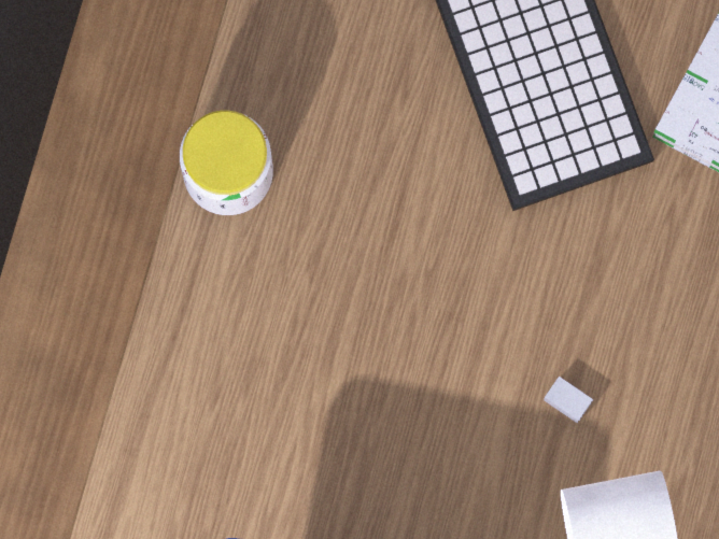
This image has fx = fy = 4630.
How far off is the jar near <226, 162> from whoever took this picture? 12.8 feet
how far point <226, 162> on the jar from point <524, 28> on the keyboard 1 foot
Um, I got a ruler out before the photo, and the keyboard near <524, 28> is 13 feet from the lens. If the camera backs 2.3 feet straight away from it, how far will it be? 15.3 feet
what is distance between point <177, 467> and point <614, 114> 1.6 feet
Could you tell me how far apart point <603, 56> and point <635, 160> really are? 0.3 feet
